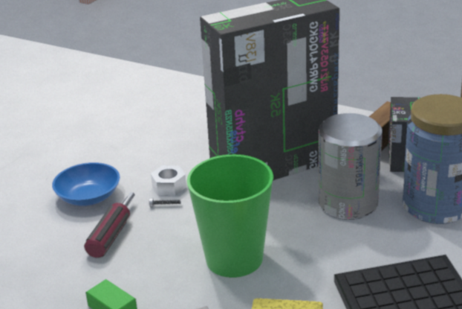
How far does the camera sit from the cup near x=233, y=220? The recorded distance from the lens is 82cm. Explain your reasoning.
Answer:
Depth = 82.0 cm (your figure)
There's nothing to calculate: the depth is 82.0 cm.
